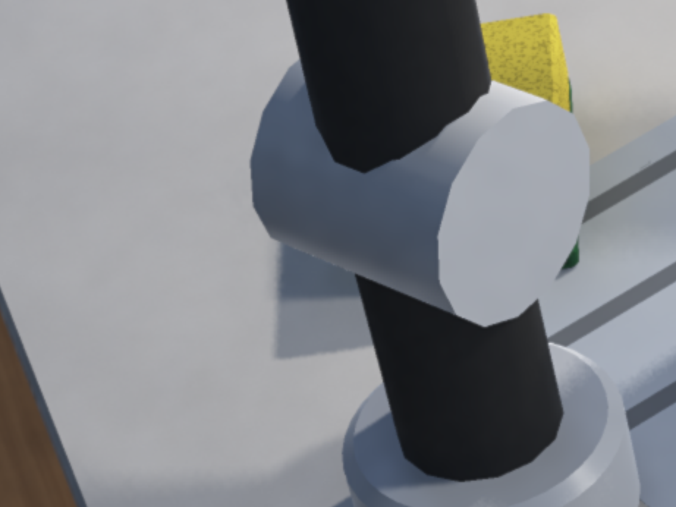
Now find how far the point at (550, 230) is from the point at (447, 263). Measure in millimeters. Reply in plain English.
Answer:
As the crow flies, the point at (447, 263) to the point at (550, 230) is 40 millimetres.
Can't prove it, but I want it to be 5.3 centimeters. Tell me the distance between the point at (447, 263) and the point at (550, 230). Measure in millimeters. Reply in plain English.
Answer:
As the crow flies, the point at (447, 263) to the point at (550, 230) is 40 millimetres.
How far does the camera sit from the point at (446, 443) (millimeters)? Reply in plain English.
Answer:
The depth of the point at (446, 443) is 1012 millimetres.
